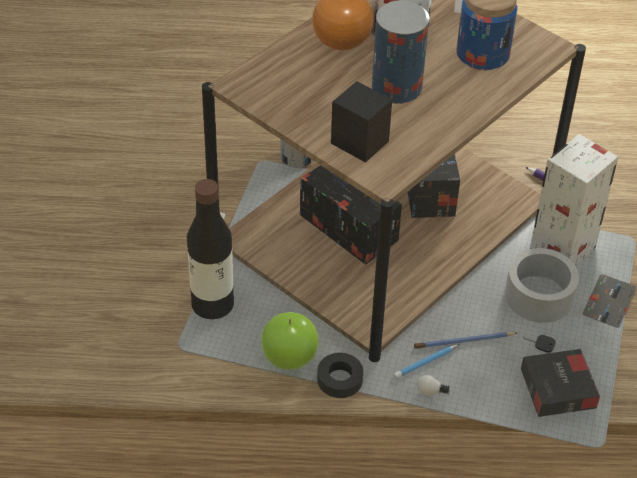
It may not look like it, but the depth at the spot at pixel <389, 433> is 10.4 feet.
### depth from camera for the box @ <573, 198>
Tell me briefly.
The box @ <573, 198> is at a depth of 6.7 feet.

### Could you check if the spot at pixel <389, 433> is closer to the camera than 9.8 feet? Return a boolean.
false

